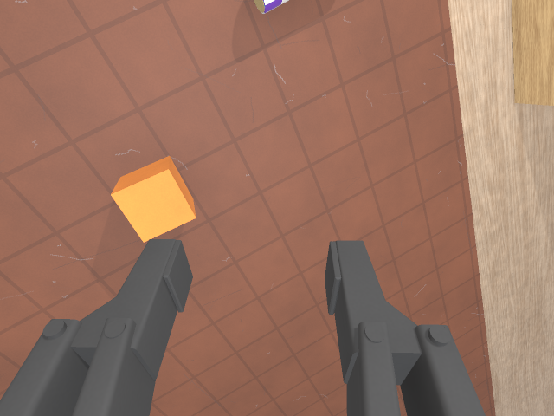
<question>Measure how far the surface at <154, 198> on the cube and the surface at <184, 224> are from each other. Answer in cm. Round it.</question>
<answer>Roughly 5 cm in a straight line.</answer>
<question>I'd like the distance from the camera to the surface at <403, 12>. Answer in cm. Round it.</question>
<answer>It's roughly 22 cm from the lens.</answer>
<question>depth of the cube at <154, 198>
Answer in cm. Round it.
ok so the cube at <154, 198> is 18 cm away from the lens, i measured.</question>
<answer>I'll go with the given 18 cm.</answer>
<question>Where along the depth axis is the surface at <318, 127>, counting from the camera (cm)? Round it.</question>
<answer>The camera is 23 cm from the surface at <318, 127>.</answer>
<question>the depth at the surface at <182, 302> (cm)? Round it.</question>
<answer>10 cm.</answer>
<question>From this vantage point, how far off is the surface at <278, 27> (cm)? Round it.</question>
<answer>The depth is 20 cm.</answer>
